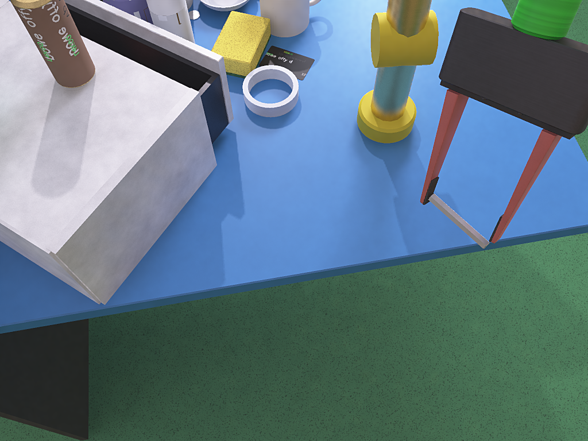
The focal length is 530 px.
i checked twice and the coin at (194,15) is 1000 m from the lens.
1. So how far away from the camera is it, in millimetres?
I think there's been a mix-up: it looks like 999 millimetres, not 1000 m.
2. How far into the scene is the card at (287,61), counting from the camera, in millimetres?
943 millimetres
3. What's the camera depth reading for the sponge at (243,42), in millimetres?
911 millimetres
